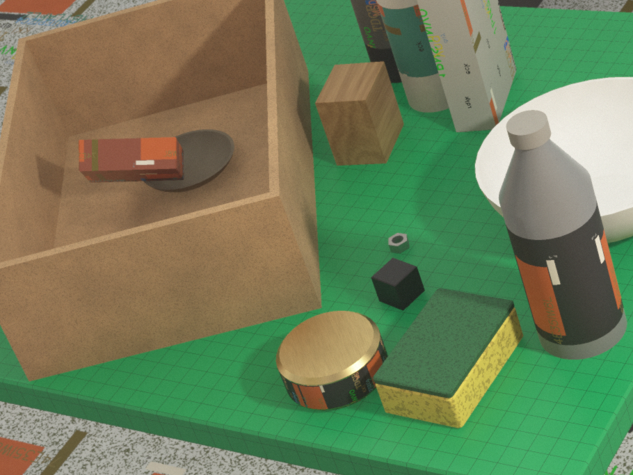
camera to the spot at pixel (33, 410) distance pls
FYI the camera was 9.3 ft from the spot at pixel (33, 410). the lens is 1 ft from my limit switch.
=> That's given as 9.3 ft.
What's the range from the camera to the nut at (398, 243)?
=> Depth: 5.3 ft.
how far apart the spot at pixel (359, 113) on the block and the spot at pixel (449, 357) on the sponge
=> It comes to 1.1 ft.
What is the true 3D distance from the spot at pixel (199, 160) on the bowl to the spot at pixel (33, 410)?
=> 3.7 ft
